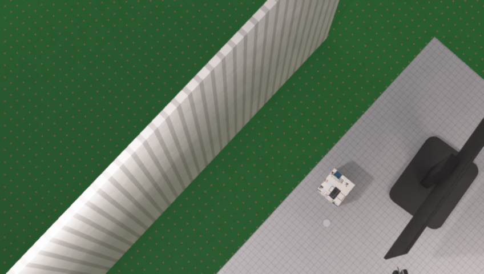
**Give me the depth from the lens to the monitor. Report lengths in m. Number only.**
2.61

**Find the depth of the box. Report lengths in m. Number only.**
2.62

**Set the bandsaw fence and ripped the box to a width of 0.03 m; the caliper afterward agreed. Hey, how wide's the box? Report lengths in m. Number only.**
0.03

